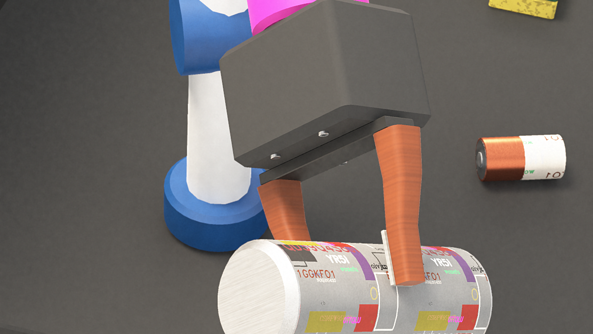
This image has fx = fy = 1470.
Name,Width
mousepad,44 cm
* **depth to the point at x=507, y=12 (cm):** 128
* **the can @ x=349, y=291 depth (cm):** 64
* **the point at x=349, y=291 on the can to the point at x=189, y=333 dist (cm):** 36
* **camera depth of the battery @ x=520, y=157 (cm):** 110
